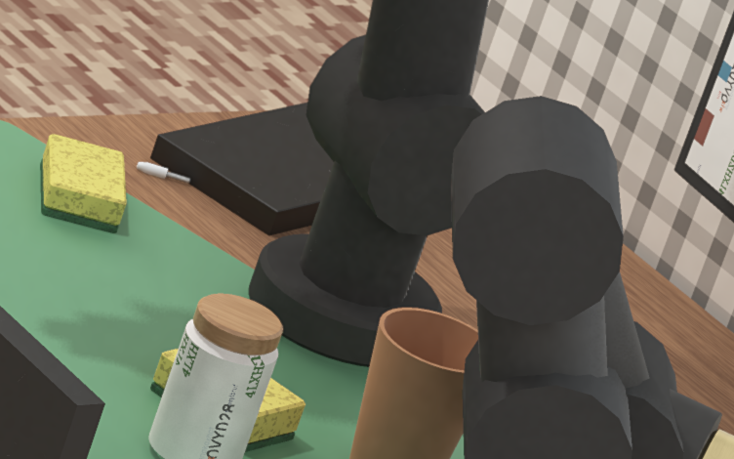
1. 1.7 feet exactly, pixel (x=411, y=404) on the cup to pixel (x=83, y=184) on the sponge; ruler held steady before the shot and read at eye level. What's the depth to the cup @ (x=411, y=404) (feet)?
about 16.5 feet
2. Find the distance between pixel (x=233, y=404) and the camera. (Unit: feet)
about 16.3 feet
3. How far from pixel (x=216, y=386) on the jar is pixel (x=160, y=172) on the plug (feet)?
about 2.1 feet
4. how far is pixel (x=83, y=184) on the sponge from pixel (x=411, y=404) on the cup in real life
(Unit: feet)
1.7 feet
